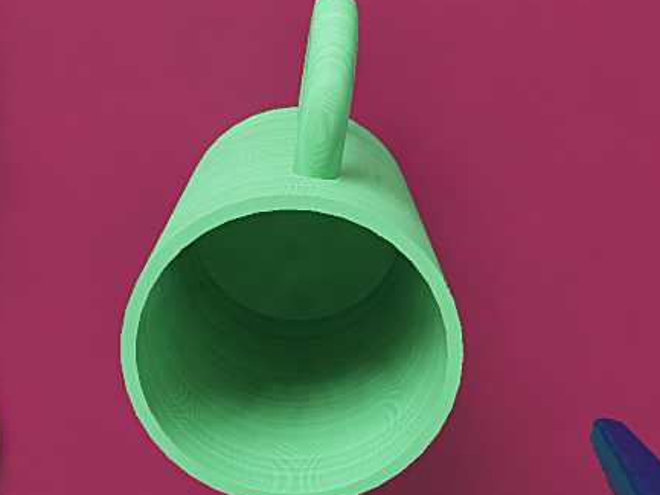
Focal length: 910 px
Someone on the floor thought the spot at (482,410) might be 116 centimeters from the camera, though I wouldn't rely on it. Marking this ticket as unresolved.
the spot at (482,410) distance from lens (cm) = 30
